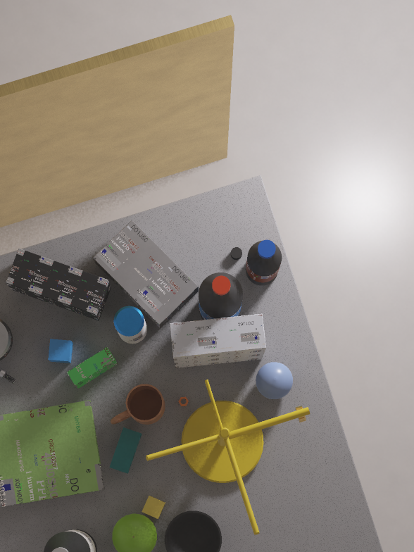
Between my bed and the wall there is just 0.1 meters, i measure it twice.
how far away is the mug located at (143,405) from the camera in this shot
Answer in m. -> 2.71
